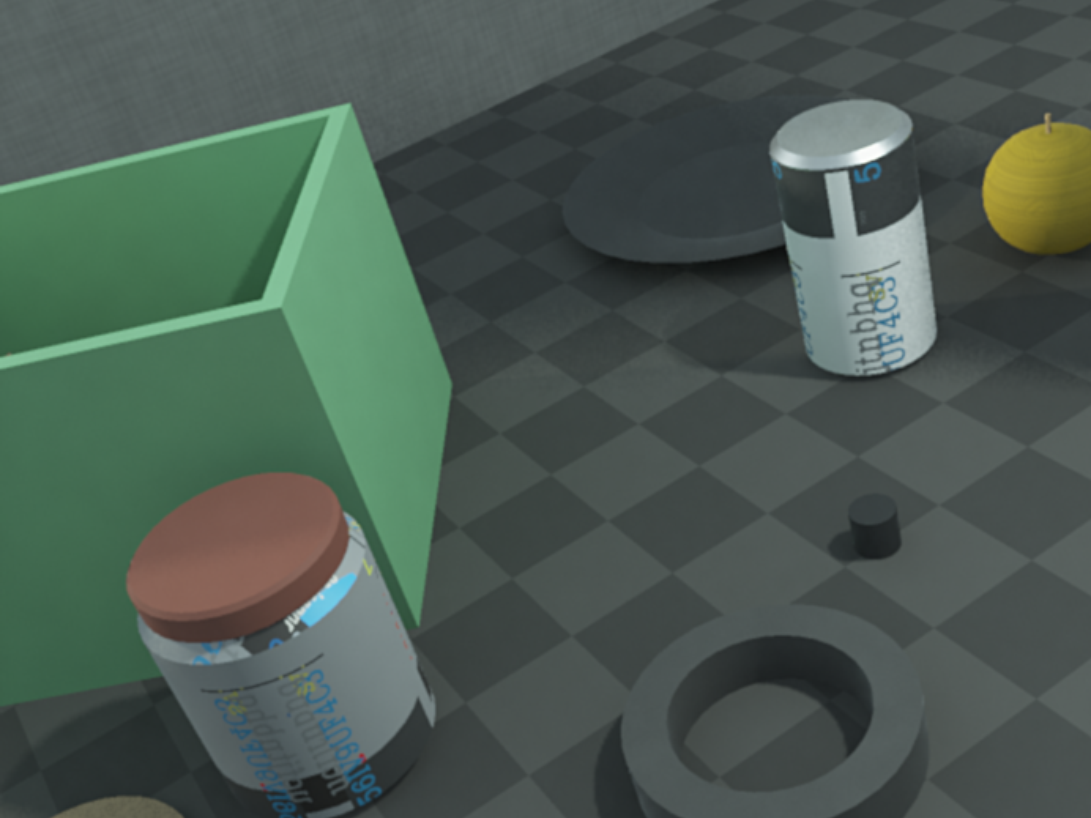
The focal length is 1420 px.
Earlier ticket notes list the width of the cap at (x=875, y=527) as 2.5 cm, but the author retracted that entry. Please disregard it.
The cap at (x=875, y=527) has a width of 1.9 cm.
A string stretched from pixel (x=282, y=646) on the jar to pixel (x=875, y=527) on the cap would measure 24.6 cm.
